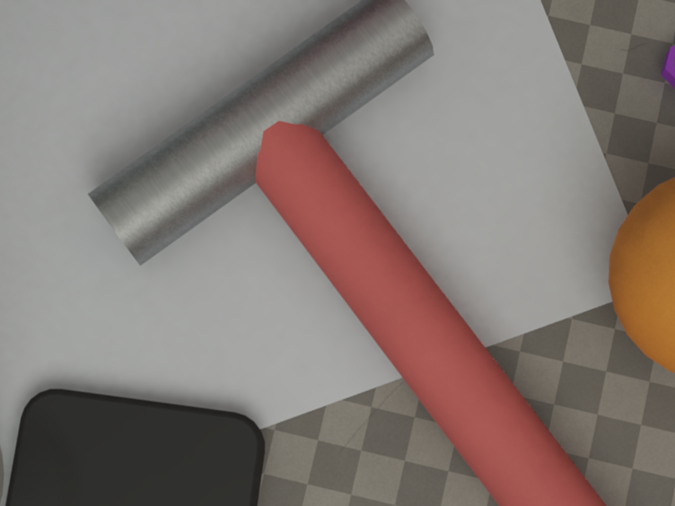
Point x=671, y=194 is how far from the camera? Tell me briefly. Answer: About 402 mm.
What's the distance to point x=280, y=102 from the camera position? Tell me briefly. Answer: About 426 mm from the camera.
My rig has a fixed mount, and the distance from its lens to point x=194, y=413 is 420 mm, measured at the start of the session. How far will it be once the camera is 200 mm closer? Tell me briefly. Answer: That comes to 220 mm.
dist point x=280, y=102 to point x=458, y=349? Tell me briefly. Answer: 88 mm
